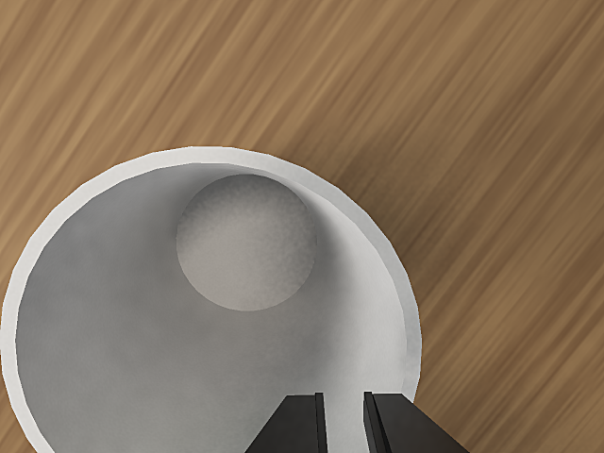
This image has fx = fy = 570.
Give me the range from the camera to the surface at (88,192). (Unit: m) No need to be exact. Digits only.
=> 0.11
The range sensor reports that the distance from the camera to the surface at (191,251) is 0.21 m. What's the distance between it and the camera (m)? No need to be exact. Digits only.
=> 0.21
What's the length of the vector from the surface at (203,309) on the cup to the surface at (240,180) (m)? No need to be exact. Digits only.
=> 0.05
